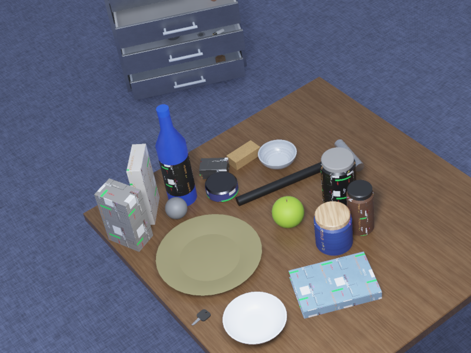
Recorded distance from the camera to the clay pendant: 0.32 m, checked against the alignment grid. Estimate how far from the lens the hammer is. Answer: around 2.29 m
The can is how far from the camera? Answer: around 2.28 m
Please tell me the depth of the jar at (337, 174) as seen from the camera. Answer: around 2.12 m
